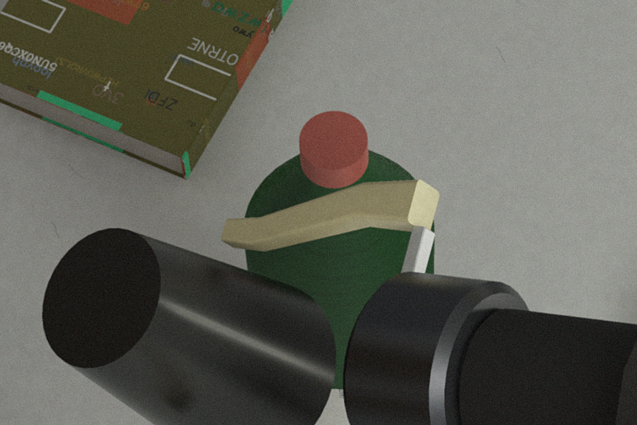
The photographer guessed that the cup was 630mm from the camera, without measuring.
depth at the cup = 1113mm
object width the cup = 70mm
